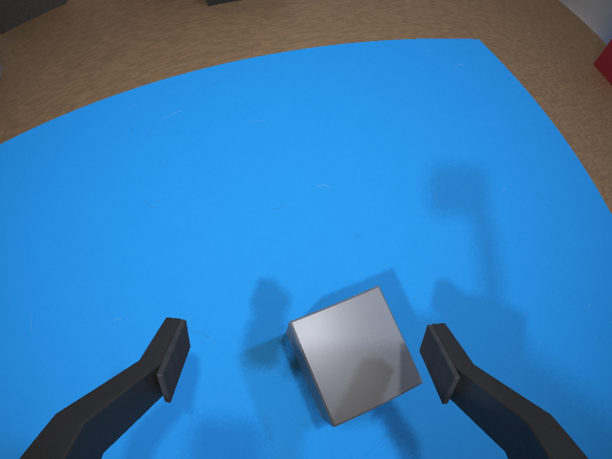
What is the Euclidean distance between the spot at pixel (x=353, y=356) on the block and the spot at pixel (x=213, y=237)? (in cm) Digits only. 11.8
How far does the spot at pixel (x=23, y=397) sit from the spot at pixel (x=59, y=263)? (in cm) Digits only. 10.2
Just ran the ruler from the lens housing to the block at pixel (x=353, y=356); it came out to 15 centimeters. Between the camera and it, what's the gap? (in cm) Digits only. 15
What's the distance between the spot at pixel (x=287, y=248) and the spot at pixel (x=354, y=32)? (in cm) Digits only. 171
